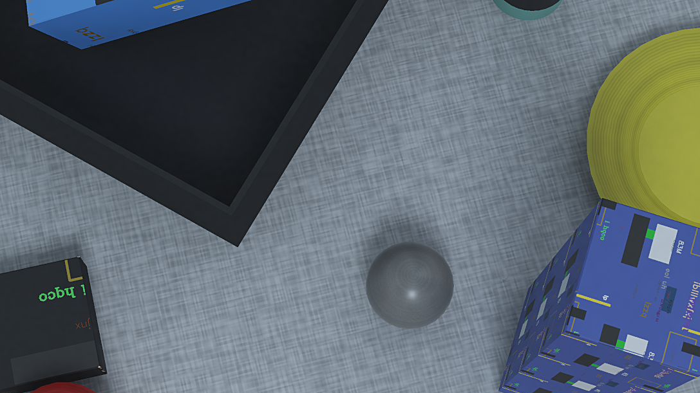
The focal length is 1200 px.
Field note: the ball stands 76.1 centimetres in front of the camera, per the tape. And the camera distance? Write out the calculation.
Depth ≈ 76.1 cm (given)
So the depth is 76.1 cm.
